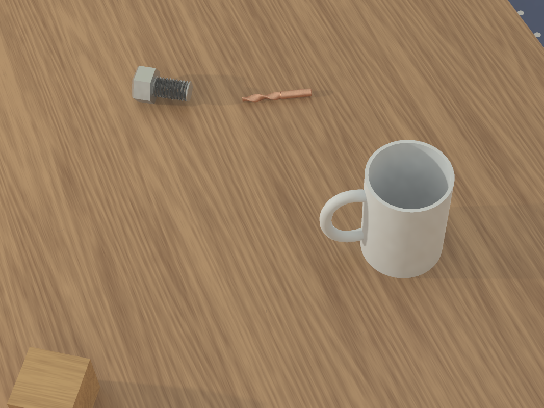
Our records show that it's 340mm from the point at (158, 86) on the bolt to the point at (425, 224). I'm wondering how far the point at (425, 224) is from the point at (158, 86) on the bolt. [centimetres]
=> 34 cm
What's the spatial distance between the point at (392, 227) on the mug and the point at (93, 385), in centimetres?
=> roughly 29.5 cm
